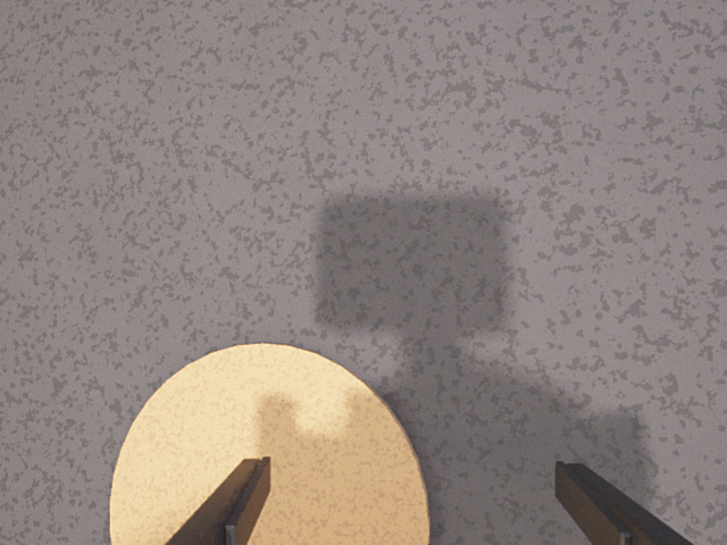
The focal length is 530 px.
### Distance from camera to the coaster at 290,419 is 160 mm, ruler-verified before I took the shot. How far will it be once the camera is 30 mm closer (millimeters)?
130 mm

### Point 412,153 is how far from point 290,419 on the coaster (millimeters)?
89 mm

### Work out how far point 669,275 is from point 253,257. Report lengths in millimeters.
123 mm

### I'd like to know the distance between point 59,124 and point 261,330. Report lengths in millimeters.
113 mm

